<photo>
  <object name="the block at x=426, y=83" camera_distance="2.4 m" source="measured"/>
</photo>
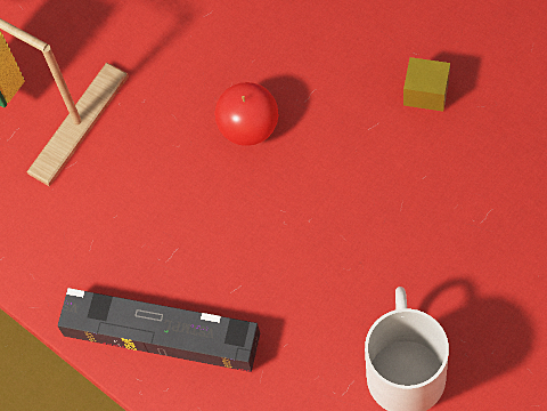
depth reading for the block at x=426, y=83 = 2.4 m
